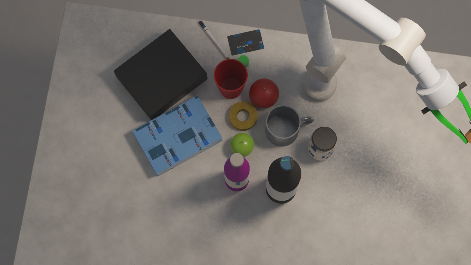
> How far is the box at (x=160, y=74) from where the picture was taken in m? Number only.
2.38
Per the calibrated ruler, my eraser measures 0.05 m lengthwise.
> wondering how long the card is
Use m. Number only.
0.08
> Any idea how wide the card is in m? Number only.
0.05
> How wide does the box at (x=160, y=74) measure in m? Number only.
0.18
